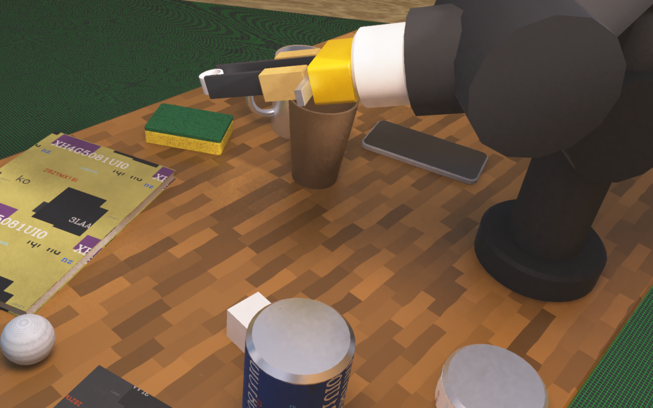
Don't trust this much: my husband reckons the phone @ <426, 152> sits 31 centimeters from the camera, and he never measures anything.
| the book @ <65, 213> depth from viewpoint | 64.6 centimeters |
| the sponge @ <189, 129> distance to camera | 77.1 centimeters |
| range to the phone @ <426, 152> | 82 centimeters |
